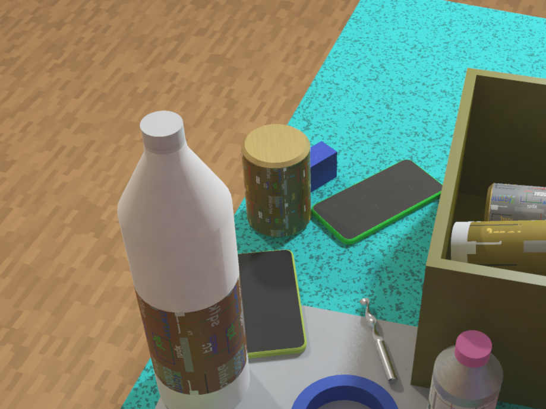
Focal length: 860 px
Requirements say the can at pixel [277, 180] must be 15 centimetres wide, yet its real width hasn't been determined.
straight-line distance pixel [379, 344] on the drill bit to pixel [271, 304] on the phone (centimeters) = 12.4
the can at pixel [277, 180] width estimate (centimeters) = 7.1
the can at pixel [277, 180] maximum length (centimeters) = 12.5
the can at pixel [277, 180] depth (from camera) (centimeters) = 91.1
